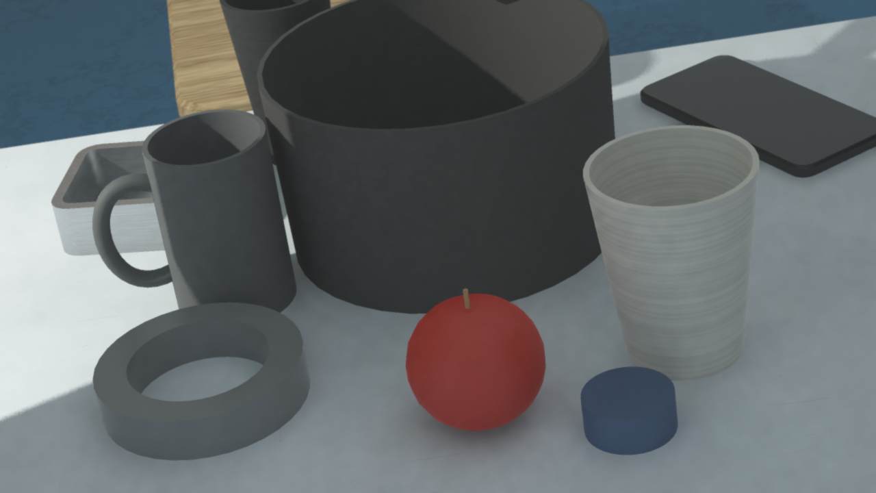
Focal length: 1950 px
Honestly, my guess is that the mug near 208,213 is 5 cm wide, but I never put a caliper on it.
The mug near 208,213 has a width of 10 cm.
